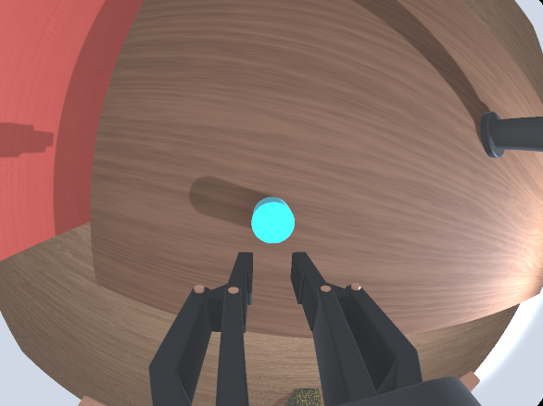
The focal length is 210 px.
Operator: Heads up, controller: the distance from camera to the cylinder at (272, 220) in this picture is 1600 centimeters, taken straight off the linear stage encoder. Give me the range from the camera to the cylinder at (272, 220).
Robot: Roughly 21.5 centimeters. The 1600 centimeters figure must have the wrong number or unit.
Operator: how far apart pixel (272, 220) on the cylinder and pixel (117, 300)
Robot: About 142 centimeters
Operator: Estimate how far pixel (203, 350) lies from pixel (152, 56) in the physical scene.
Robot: About 31.8 centimeters
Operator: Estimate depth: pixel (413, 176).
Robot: About 24.9 centimeters
